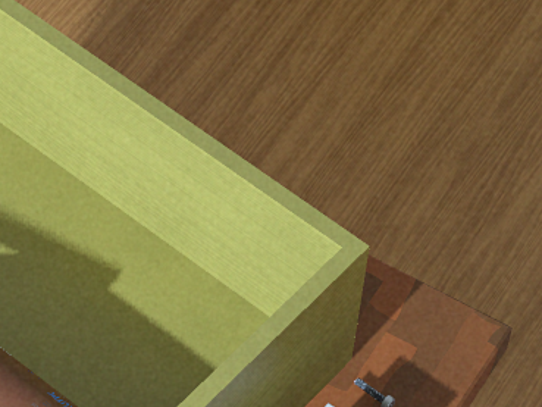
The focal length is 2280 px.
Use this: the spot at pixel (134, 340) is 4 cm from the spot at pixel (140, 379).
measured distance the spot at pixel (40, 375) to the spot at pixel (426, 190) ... 168 cm
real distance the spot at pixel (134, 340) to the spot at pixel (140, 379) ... 4 cm
